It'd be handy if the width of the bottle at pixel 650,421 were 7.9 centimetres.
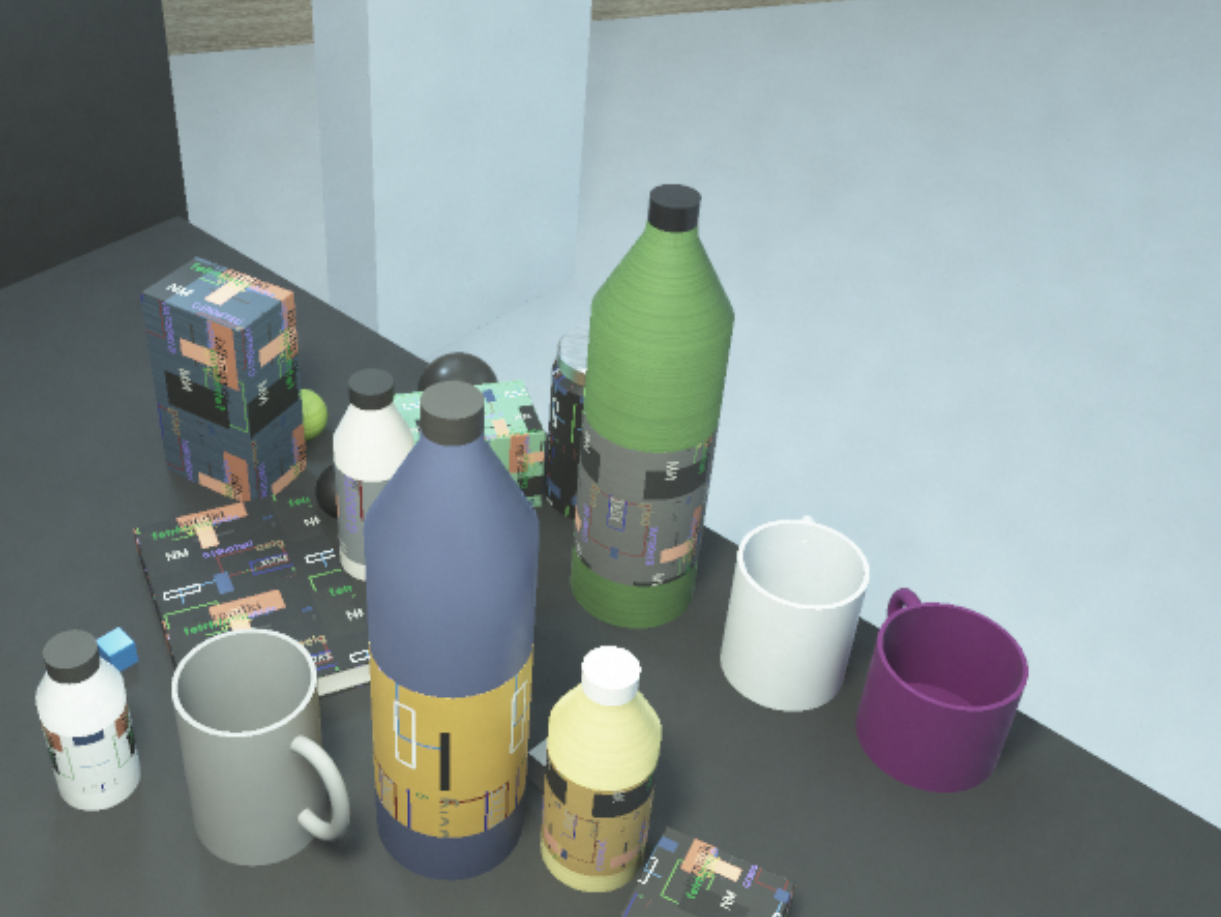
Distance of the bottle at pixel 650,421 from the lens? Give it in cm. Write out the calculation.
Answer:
Physical span: about 8.5 cm
Edge pixels: (584, 396), (719, 415)
Span in the image = sqrt((719 - 584)^2 + (415 - 396)^2) = 136 px
Focal length: about 1400 px
Depth = focal length * physical span / span in the image = 1400 * 8.5 / 136 = 87.5 cm
